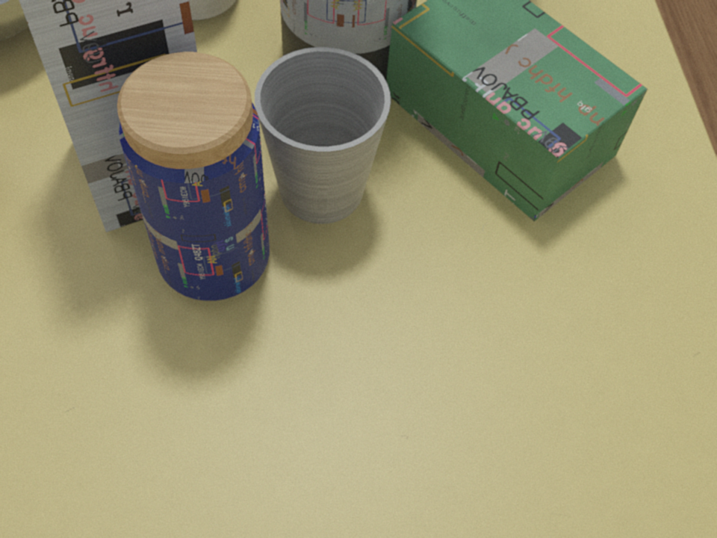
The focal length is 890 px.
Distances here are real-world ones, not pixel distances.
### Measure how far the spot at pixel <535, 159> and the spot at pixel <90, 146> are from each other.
244 mm

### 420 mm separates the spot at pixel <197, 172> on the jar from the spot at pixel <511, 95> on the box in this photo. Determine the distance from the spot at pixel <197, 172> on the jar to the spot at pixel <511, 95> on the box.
420 mm

